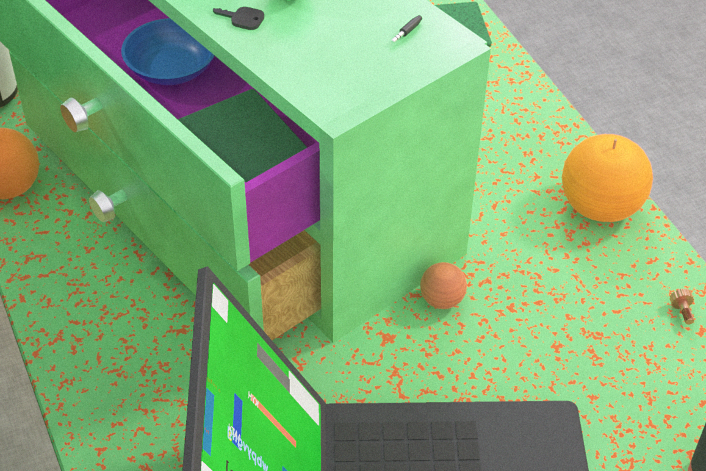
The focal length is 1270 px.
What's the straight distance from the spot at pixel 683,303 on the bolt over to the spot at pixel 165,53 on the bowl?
497 millimetres
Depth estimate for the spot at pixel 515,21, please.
2745 millimetres
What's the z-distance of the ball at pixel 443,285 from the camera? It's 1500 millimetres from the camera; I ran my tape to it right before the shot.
1500 millimetres
